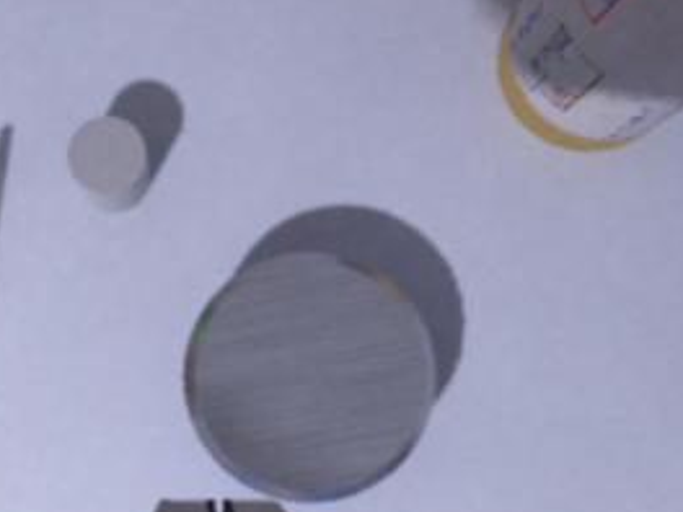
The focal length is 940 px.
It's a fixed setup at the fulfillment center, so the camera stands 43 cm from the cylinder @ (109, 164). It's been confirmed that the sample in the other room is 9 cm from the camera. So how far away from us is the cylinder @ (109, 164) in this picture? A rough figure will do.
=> 43 cm from the camera.
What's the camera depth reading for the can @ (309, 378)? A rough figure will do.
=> The camera is 42 cm from the can @ (309, 378).
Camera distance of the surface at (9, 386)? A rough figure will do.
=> 44 cm.
